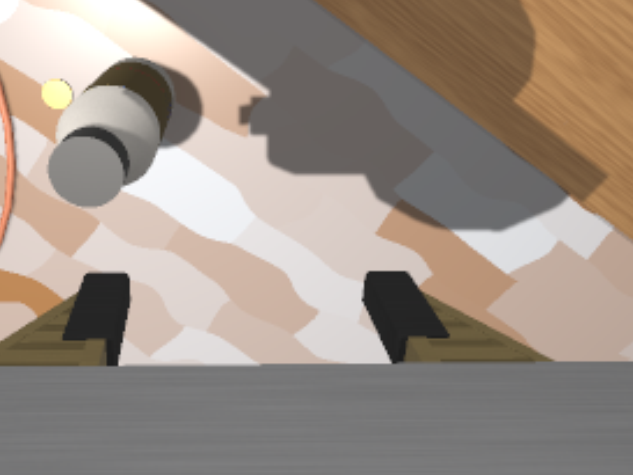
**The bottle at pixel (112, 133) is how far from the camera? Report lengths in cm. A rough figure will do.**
Approximately 21 centimeters.

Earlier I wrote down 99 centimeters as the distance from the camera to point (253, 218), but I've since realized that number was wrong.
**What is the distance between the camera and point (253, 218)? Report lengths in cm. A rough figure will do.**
Approximately 37 centimeters.

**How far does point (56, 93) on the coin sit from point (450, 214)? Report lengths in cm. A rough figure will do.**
Approximately 26 centimeters.

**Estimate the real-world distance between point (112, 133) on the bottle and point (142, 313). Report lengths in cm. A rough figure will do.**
Approximately 20 centimeters.

